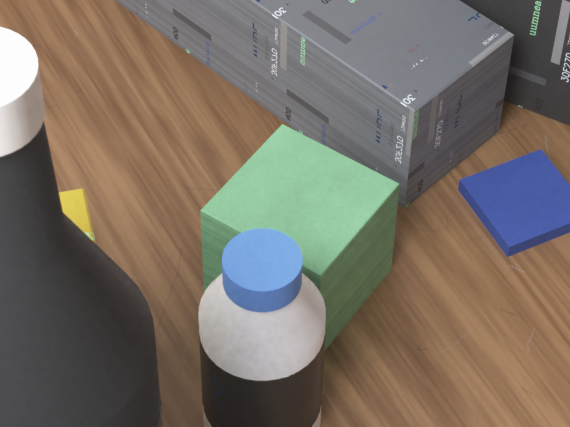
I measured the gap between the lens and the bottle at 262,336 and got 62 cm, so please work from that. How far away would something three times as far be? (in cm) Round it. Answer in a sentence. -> That would be 186 cm.
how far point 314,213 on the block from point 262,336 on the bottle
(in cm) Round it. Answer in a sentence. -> It comes to 9 cm.
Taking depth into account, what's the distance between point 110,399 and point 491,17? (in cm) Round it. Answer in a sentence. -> I get 37 cm.
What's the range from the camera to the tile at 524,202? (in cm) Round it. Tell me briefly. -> Depth: 77 cm.
